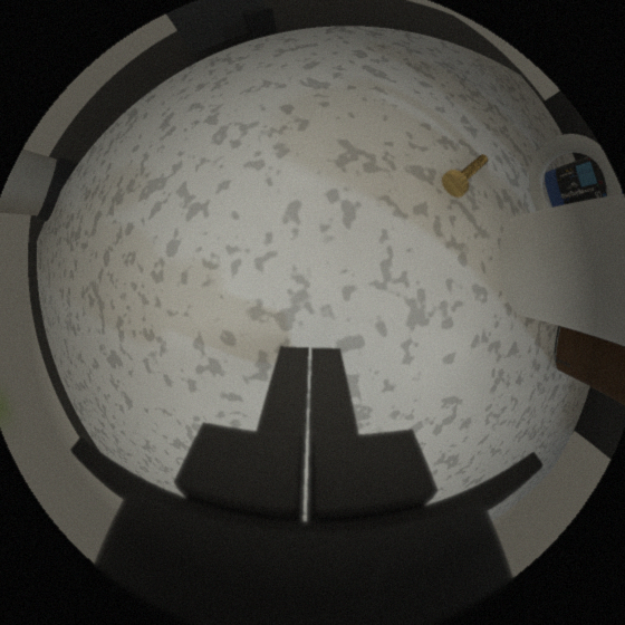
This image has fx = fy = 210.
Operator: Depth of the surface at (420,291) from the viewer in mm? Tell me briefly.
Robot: Somewhere near 89 millimeters.
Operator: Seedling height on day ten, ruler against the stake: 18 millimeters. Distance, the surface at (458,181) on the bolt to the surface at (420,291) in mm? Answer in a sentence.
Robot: They're about 60 millimeters apart.
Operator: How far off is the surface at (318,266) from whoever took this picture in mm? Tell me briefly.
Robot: 89 millimeters, roughly.
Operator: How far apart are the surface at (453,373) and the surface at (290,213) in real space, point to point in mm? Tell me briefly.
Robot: approx 120 millimeters
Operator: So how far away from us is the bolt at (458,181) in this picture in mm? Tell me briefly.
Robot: Looks like 67 millimeters.
